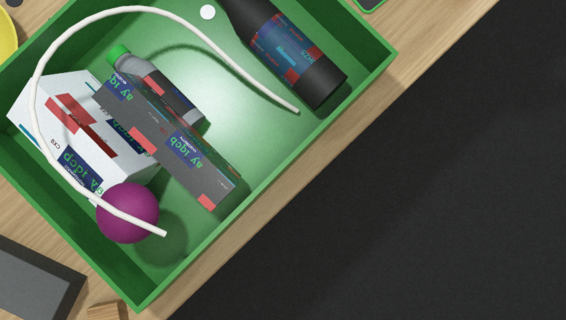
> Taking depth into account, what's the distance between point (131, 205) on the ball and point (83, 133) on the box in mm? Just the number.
104
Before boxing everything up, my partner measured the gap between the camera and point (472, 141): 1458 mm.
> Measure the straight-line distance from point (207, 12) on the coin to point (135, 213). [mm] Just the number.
323
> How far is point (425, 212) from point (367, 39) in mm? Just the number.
849
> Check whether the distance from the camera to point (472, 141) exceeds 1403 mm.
Yes
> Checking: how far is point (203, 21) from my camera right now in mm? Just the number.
790
